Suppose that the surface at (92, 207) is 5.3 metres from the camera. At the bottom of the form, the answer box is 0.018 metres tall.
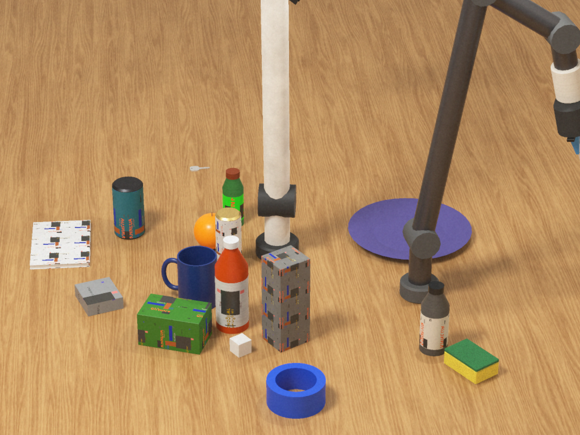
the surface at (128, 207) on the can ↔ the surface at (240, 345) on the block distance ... 0.7 metres
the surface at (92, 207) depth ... 5.3 metres
